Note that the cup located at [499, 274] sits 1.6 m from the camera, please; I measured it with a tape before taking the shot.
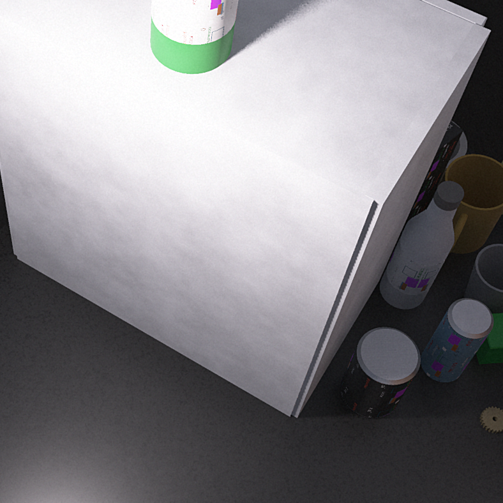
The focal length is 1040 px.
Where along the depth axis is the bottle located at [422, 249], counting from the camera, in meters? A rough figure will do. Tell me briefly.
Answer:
The distance from the camera to the bottle located at [422, 249] is 1.5 m.
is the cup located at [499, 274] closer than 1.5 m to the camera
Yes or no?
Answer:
no
